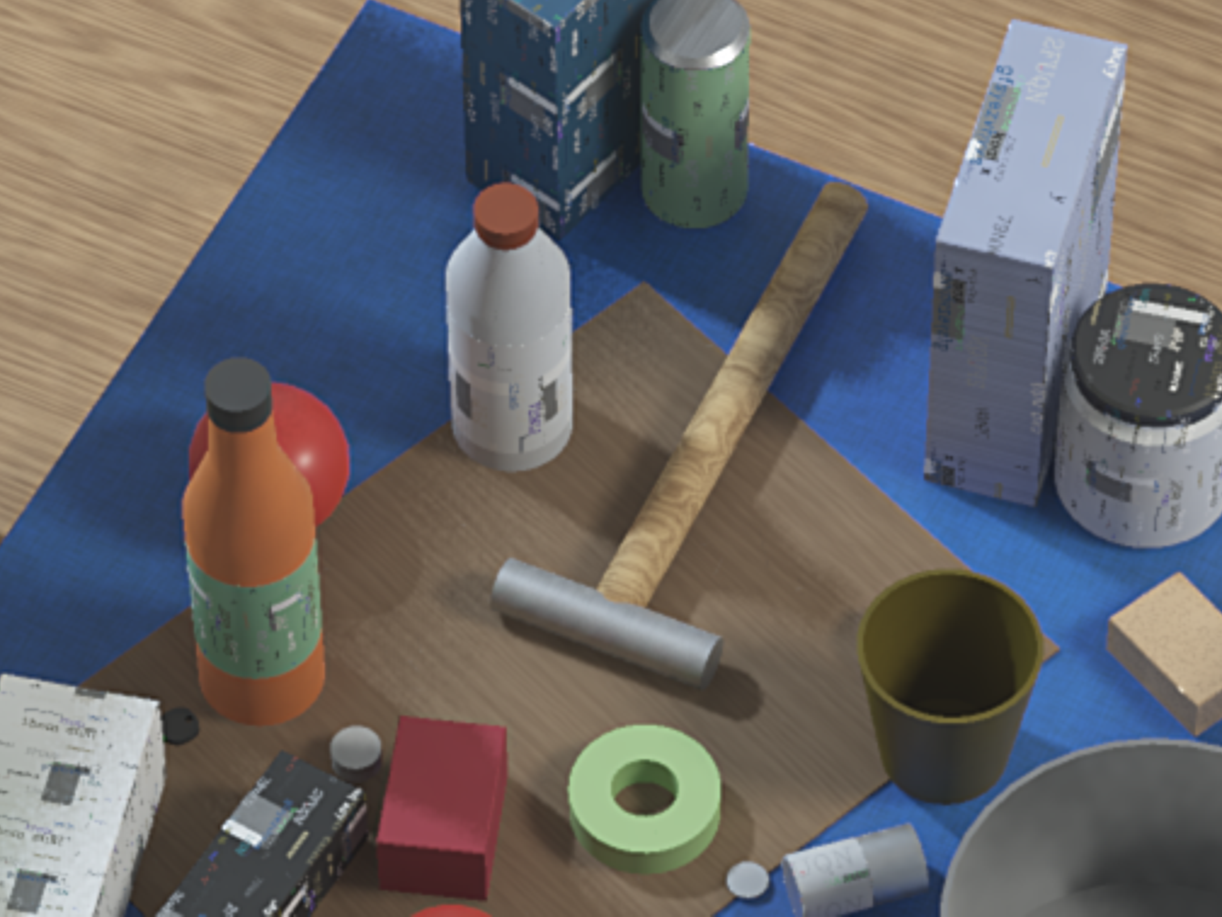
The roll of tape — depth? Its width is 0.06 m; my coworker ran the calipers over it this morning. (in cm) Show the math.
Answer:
Physical size ≈ 6.0 cm (your figure)
Endpoints: (570, 799), (718, 799)
Size in pixels = 718 − 570 = 148 px
Focal length ≈ 6850 px
Depth = focal length × physical size ÷ size in pixels = 6850 × 6.0 ÷ 148 = 277.7 cm
